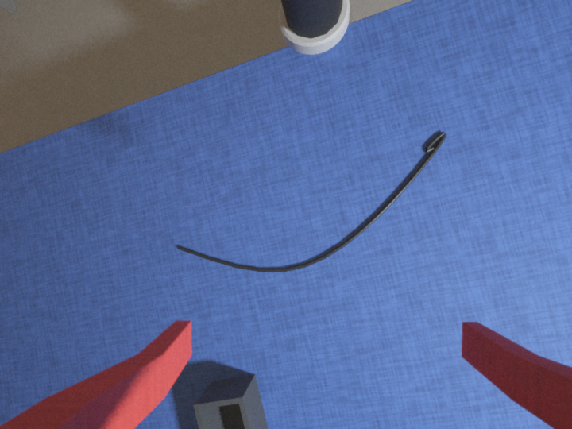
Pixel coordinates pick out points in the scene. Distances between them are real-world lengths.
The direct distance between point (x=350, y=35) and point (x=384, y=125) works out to 0.128 meters.
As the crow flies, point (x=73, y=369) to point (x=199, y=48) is 1.157 meters.
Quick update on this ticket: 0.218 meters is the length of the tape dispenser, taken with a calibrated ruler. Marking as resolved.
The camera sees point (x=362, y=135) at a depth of 0.354 meters.
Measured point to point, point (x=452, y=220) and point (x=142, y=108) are 0.452 meters apart.
